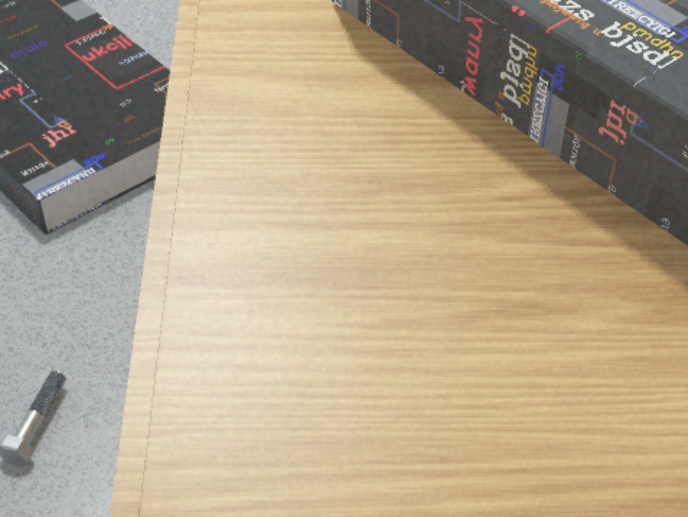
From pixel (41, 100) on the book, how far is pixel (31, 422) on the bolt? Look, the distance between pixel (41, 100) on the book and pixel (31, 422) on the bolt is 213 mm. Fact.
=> 213 mm
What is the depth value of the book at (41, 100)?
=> about 682 mm
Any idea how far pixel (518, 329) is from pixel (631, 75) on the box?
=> about 59 mm
